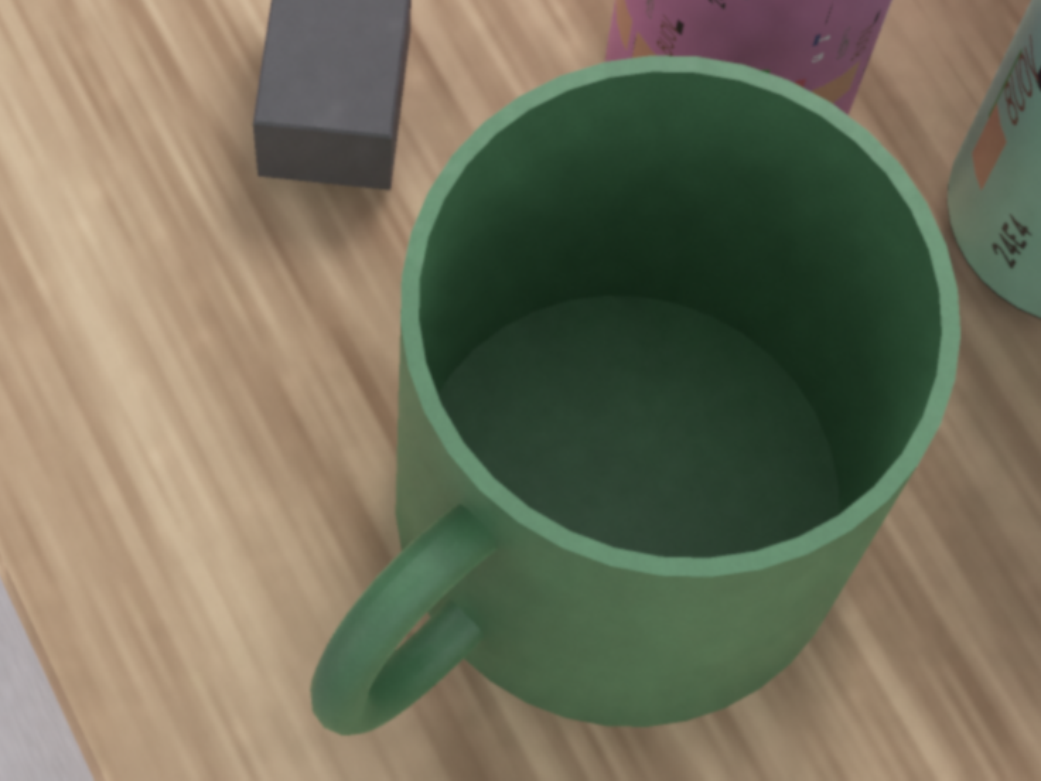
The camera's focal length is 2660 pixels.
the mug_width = 3.3 inches
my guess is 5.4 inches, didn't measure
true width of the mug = 3.3 inches
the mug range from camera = 21.2 inches
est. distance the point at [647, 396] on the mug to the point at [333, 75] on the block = 3.6 inches
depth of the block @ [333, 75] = 21.4 inches
